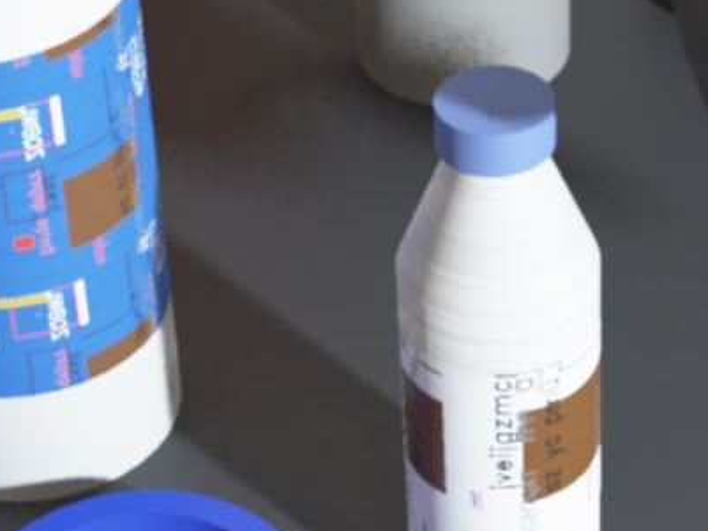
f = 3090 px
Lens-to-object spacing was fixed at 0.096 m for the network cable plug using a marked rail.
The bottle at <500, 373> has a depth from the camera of 0.785 m.
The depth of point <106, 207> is 0.853 m.
